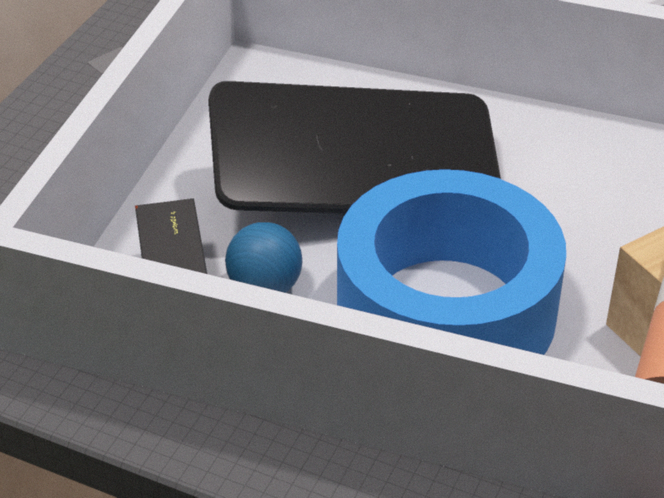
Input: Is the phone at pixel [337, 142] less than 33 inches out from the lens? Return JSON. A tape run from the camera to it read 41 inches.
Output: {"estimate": false}
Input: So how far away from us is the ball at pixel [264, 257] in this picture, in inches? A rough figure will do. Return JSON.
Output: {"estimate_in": 38}
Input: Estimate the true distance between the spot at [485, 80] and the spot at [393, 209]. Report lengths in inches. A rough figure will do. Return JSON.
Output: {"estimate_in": 10}
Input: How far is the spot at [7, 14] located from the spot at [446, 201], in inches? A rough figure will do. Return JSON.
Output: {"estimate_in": 23}
